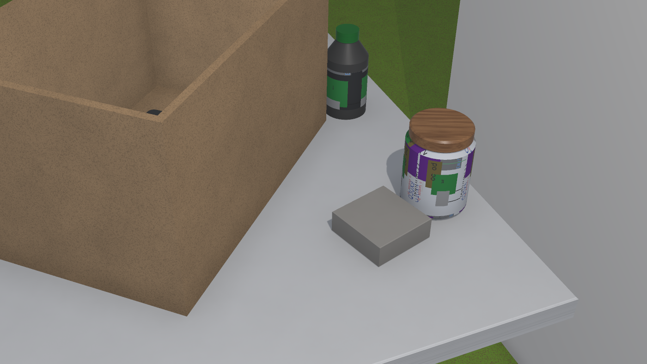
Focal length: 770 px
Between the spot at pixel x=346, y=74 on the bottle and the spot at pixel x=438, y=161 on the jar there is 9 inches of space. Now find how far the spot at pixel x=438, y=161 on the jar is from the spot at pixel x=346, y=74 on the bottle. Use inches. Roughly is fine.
9 inches
